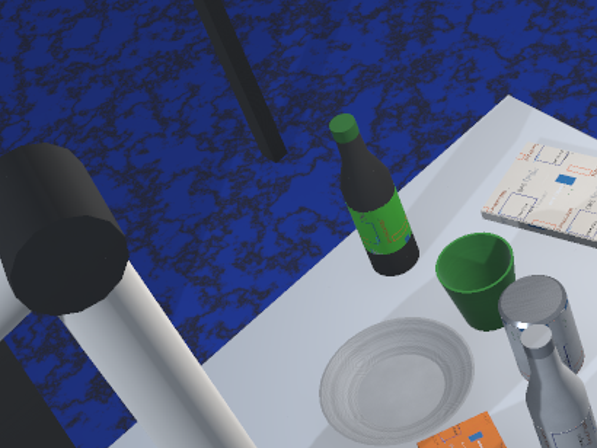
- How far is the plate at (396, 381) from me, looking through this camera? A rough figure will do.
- 2m
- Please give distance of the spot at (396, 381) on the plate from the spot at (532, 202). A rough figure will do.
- 0.3m
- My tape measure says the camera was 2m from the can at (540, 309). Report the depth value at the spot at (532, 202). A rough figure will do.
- 2.3m
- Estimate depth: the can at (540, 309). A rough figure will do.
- 2m
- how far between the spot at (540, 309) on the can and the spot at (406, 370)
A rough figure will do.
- 0.2m
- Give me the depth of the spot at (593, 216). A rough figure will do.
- 2.2m
